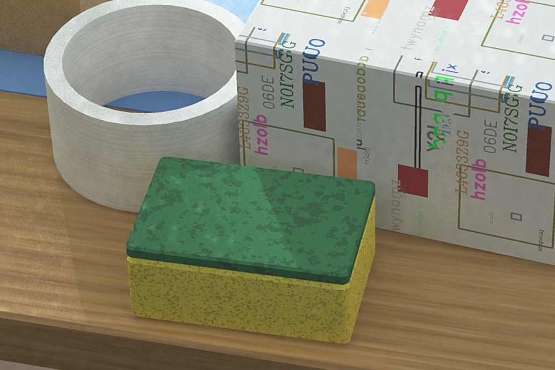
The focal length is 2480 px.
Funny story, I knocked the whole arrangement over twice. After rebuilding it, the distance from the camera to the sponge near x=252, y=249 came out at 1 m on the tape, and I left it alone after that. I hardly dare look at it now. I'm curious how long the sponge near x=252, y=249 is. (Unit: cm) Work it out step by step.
Distance = 100.0 cm (your figure)
Edges: (131, 232), (371, 264)
Size in the image = √((371 − 131)² + (264 − 232)²) = 242 px
Actual size = distance × size in the image / focal length = 100.0 × 242 / 2480 = 9.8 cm
